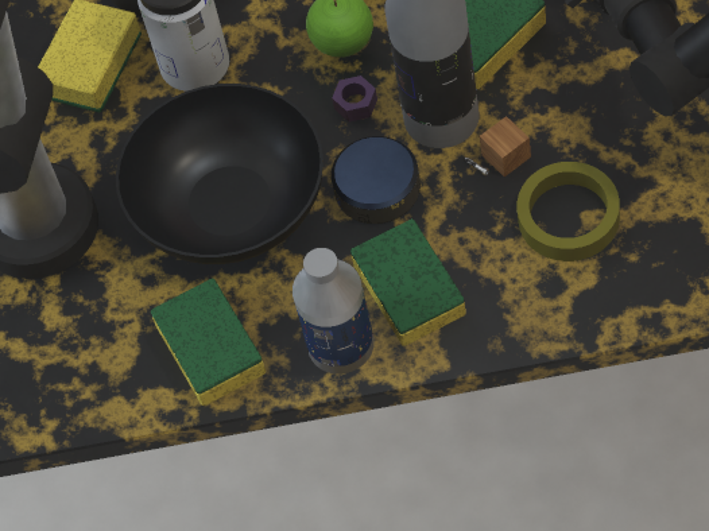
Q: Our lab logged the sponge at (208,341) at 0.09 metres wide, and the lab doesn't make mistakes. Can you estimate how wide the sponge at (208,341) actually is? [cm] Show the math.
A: Physical size: about 9.0 cm (as stated)
There's nothing to calculate: the width is 9.0 cm.
